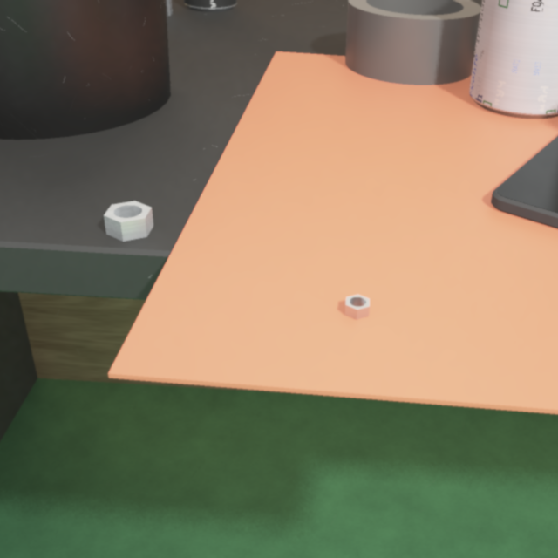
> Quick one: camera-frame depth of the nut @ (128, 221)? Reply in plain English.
It's about 33.2 cm away.
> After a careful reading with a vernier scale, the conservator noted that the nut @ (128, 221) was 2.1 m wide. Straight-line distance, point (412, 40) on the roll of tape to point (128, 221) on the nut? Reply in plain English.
The distance is about 29 cm.
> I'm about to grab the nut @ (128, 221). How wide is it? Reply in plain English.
It looks closer to 2.1 cm, so I'd double-check that 2.1 m.
